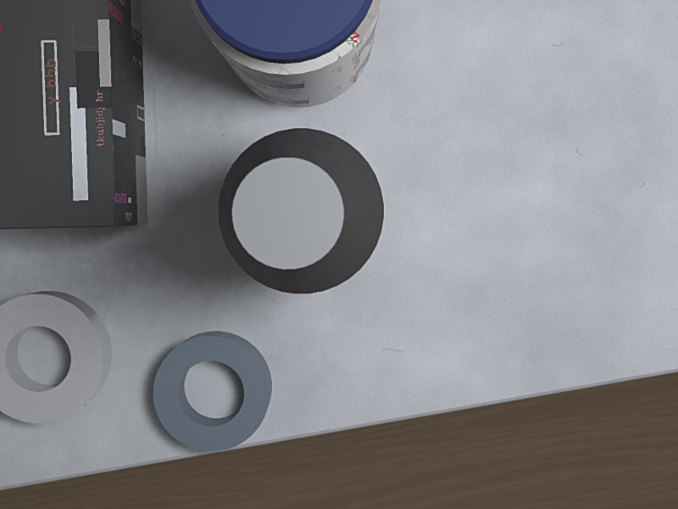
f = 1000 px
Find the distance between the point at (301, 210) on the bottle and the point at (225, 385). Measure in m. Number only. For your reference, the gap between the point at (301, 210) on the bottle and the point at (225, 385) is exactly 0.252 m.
0.252
